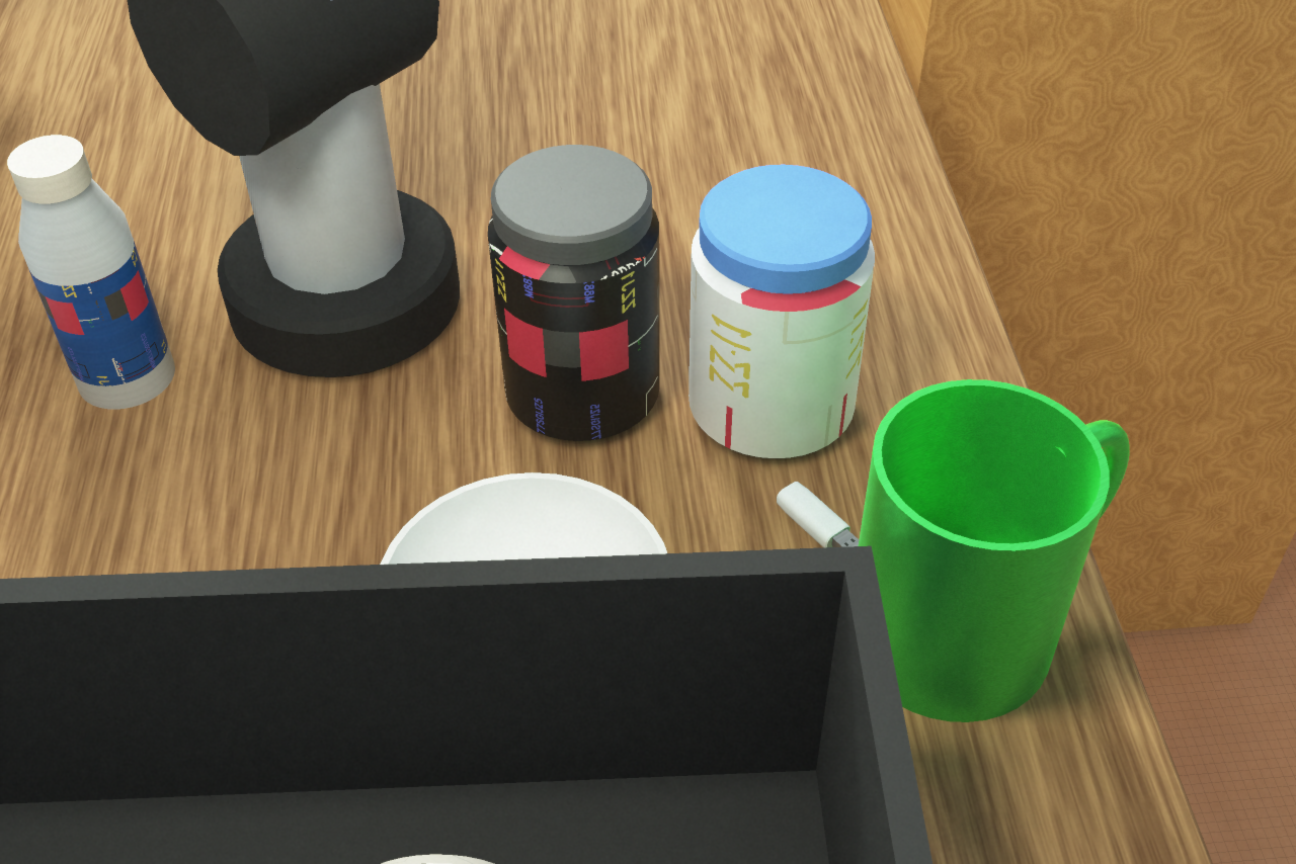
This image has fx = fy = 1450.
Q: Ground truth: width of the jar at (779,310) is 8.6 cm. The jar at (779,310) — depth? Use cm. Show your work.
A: Real span ~ 8.6 cm (given)
Opposite edges: (691, 310), (867, 313)
Apparent span = sqrt((867 - 691)**2 + (313 - 310)**2) = 176 px
Depth = focal length * real span / apparent span = 1450 * 8.6 / 176 = 70.9 cm
